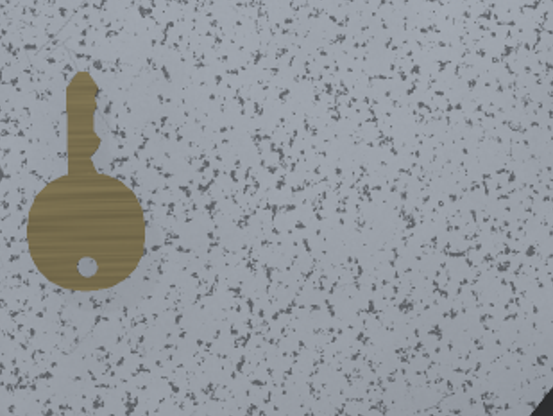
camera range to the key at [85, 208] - 0.208 m.
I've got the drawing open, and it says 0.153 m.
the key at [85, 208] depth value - 0.153 m.
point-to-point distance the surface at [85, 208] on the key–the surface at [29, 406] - 0.03 m.
